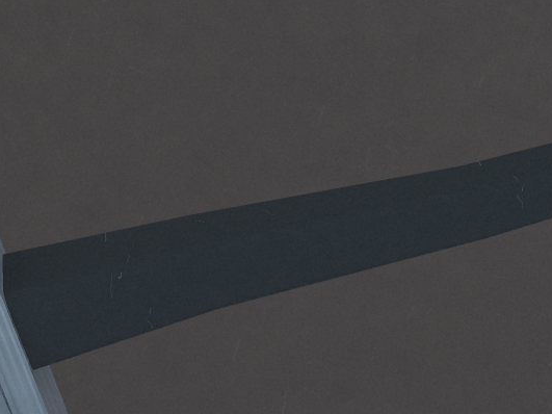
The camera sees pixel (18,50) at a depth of 1549 millimetres.
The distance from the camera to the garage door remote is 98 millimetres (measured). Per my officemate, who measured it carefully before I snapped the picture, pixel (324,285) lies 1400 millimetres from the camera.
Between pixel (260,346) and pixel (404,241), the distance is 1151 millimetres.
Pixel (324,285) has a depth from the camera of 1400 millimetres.
